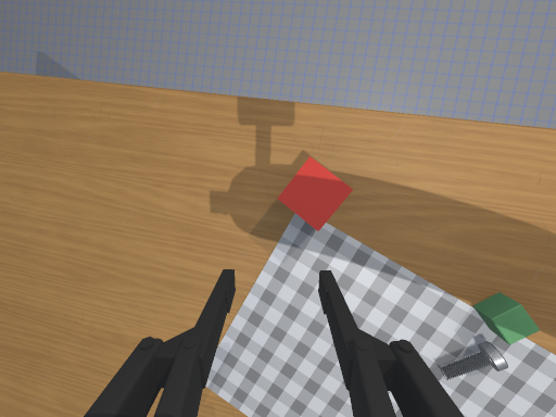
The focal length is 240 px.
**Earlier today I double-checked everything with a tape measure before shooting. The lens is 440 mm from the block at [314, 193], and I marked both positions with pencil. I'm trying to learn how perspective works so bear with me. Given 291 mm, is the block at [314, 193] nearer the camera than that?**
no

